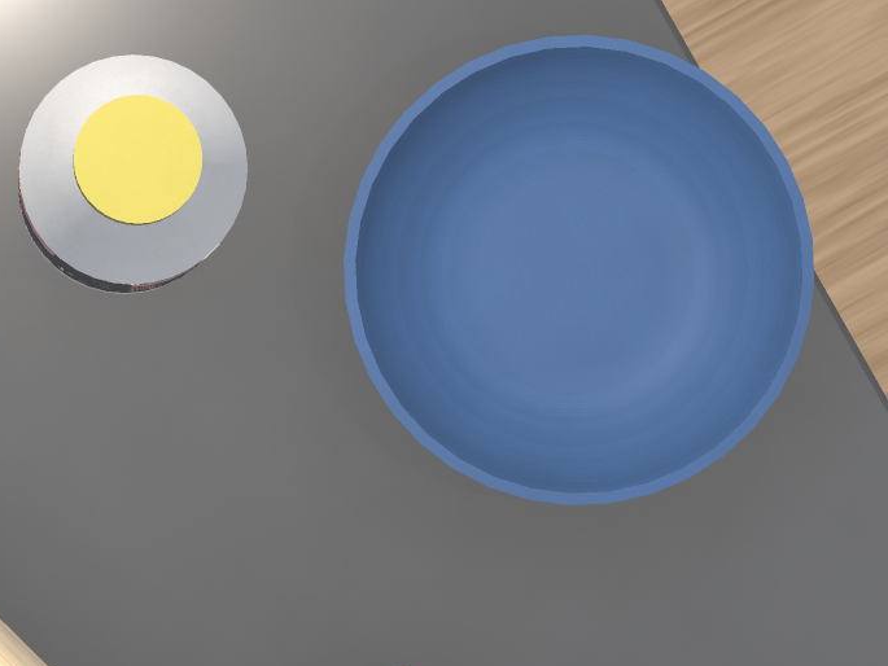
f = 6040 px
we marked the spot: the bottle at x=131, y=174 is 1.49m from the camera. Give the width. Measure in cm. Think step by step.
Depth = 149.0 cm (as stated)
Edges: (45, 257), (213, 88)
Apparent size = sqrt((213 - 45)^2 + (257 - 88)^2) = 238 px
True size = depth * apparent size / focal length = 149.0 * 238 / 6040 = 5.9 cm
